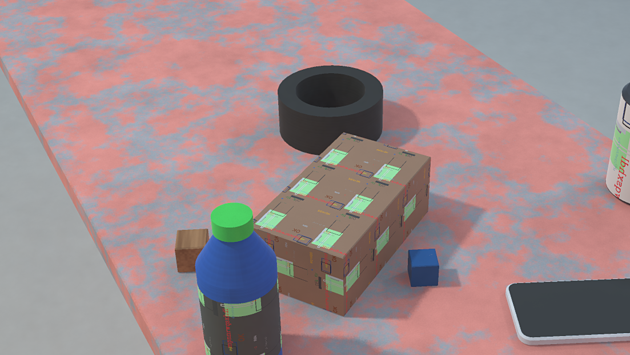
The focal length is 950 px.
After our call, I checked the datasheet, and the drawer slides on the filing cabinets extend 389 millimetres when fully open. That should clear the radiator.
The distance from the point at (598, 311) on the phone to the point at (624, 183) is 174 millimetres.
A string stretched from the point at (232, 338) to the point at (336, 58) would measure 557 millimetres.
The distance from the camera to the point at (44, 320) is 1845 millimetres.
